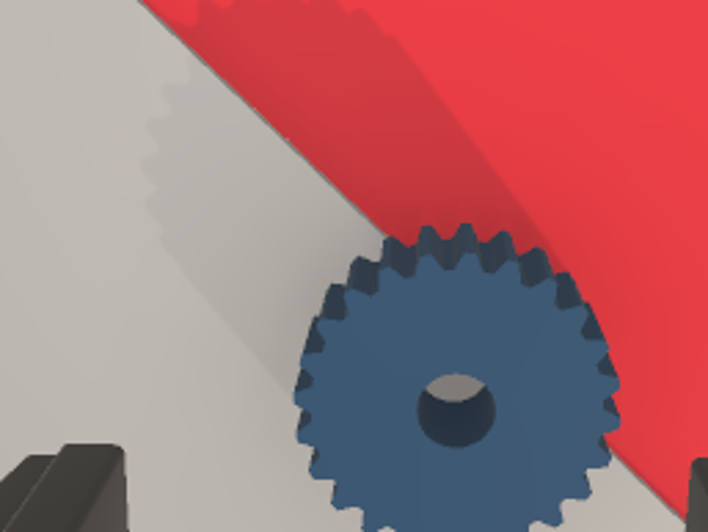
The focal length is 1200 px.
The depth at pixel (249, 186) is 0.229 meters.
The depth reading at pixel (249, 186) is 0.229 meters.
